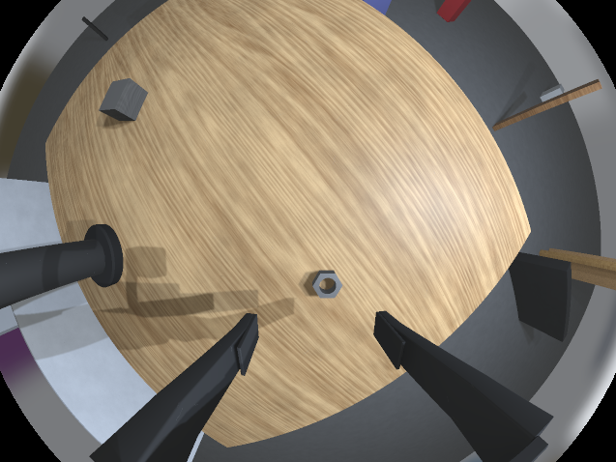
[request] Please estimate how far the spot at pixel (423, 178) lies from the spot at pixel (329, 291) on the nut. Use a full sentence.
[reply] Measured in 3D, the distance from the spot at pixel (329, 291) on the nut to the spot at pixel (423, 178) is 162 millimeters.
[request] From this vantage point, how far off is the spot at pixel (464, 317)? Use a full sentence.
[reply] In camera coordinates, the spot at pixel (464, 317) has a depth of 222 millimeters.
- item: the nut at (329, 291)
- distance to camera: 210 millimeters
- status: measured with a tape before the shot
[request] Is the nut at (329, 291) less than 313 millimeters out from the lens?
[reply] yes
